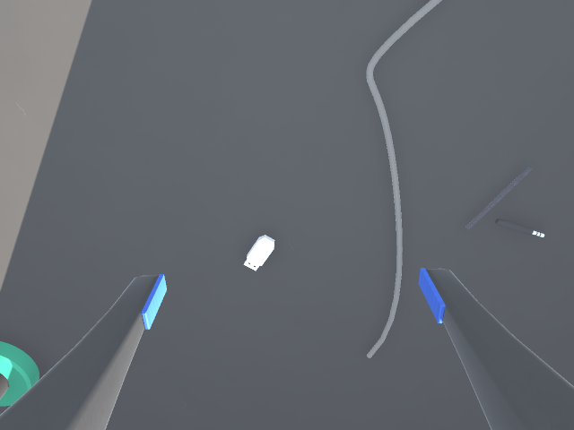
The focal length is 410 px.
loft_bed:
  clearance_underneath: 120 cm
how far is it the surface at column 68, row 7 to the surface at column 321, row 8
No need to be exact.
~19 cm
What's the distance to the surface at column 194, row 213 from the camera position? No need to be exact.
~39 cm
